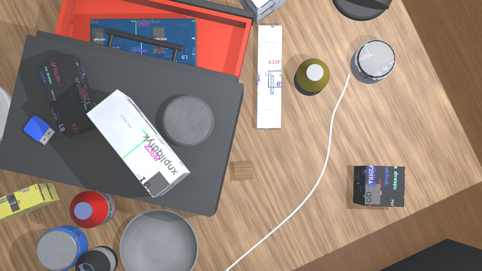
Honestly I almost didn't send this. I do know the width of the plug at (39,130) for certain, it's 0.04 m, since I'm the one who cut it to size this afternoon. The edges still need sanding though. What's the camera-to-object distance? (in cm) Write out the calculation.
Actual size = 4.0 cm (your figure)
Opposite edges: (28, 122), (49, 138)
Size in pixels = √((49 - 28)² + (138 - 122)²) = 26 px
Focal length ≈ 1050 px
Depth = focal length · actual size / size in pixels = 1050 · 4.0 / 26 = 161.5 cm
